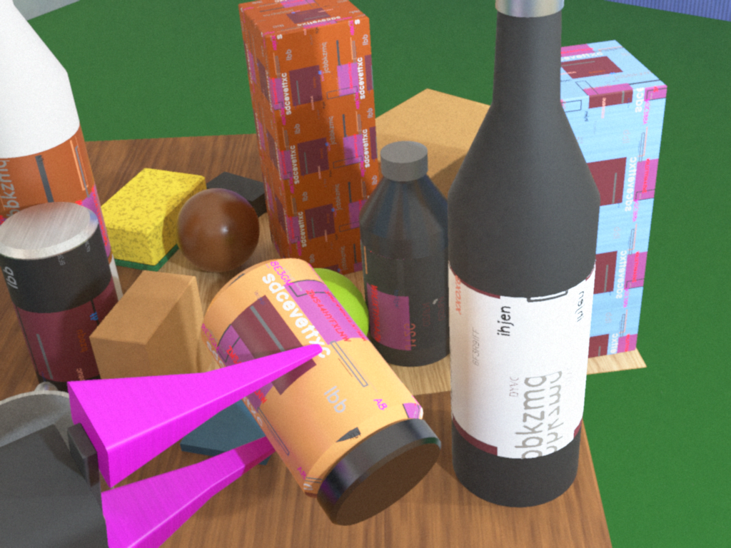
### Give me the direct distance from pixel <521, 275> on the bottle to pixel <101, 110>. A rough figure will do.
3.05 metres

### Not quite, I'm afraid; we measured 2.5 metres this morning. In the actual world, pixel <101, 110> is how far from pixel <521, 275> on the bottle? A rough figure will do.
2.5 metres

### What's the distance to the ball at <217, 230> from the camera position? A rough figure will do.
0.61 metres

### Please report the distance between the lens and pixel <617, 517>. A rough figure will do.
1.41 metres

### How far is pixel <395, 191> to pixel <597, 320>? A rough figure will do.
0.13 metres

